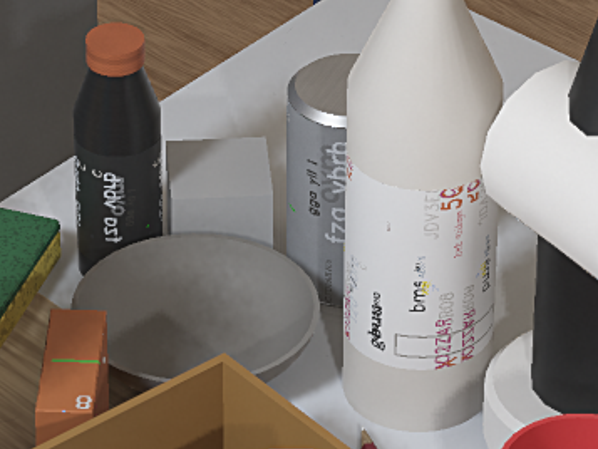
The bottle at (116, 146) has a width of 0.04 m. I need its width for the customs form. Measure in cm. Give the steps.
True size: about 4.0 cm (from the question)
There's nothing to calculate: the width is 4.0 cm.
